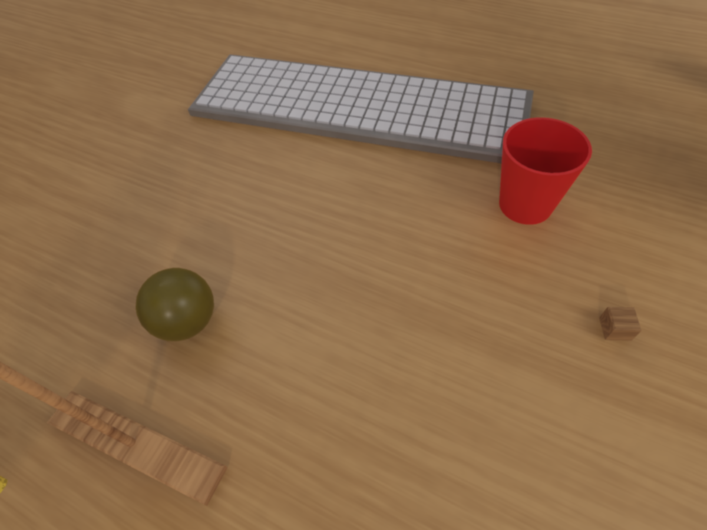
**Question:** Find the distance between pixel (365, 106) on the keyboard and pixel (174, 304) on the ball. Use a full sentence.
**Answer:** Measured point to point, pixel (365, 106) on the keyboard and pixel (174, 304) on the ball are 13.8 in apart.

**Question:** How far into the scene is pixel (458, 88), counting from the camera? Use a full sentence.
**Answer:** Seen from the camera, pixel (458, 88) lies at a depth of 23.8 in.

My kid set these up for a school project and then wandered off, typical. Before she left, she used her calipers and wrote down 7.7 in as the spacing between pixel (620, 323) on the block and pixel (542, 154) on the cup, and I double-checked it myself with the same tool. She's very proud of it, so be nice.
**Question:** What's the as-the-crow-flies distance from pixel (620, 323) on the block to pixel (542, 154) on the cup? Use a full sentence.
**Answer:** Pixel (620, 323) on the block and pixel (542, 154) on the cup are 7.7 in apart.

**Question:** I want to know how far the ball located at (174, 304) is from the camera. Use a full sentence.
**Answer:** Measured from the camera, the ball located at (174, 304) is 16 in away.

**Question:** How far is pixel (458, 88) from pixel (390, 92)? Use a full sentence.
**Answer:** The distance from pixel (458, 88) to pixel (390, 92) is 3.6 in.

